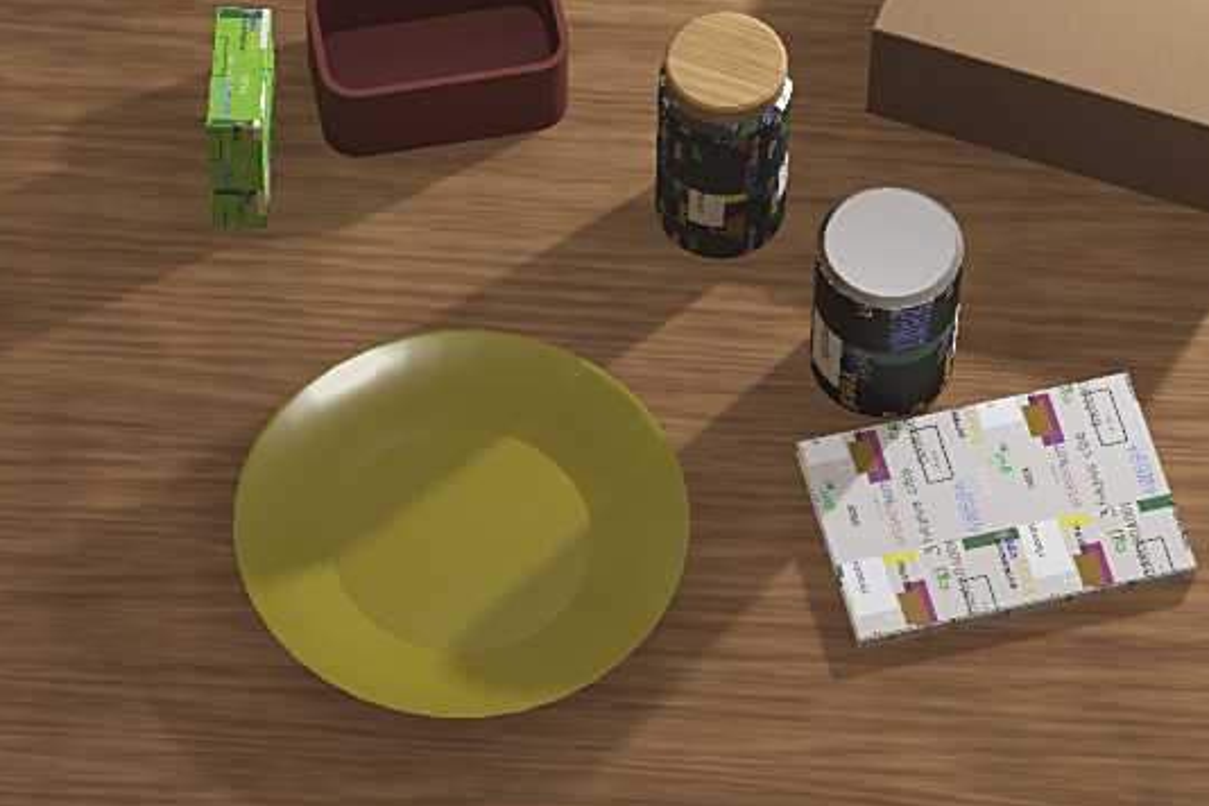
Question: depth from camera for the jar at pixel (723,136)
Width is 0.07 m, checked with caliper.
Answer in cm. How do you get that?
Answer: Real size ~ 7.0 cm (from the question)
Opposite edges: (656, 132), (787, 139)
Apparent size = sqrt((787 - 656)**2 + (139 - 132)**2) = 131 px
Focal length ~ 6830 px
Depth = focal length * real size / apparent size = 6830 * 7.0 / 131 = 365.0 cm
